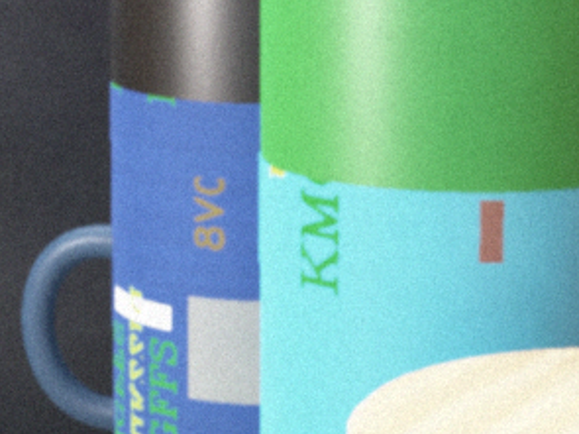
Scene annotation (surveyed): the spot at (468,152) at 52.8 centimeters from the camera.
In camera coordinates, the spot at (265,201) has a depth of 56.4 centimeters.
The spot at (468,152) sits 52.8 centimeters from the camera.
